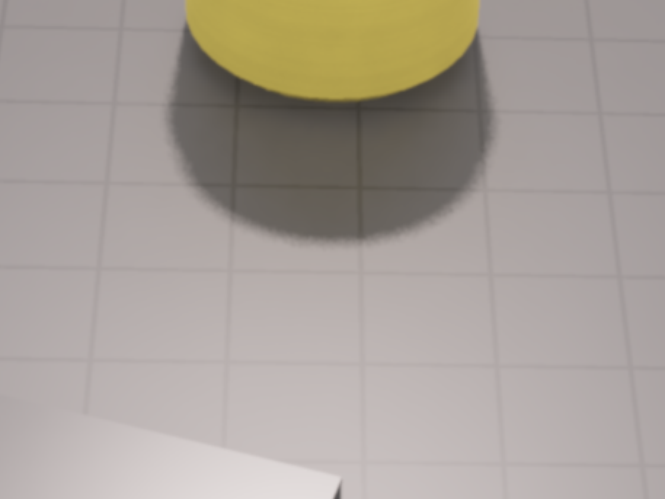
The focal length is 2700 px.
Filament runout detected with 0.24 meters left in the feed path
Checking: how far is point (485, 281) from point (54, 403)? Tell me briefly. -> The 3D distance between point (485, 281) and point (54, 403) comes to 0.12 meters.
